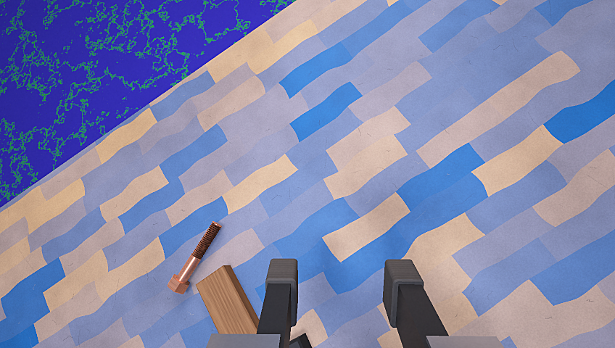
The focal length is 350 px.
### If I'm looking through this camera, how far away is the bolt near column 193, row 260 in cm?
around 24.2 cm

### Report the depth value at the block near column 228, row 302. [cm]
around 22.6 cm

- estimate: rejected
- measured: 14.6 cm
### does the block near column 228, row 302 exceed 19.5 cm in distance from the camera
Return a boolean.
false

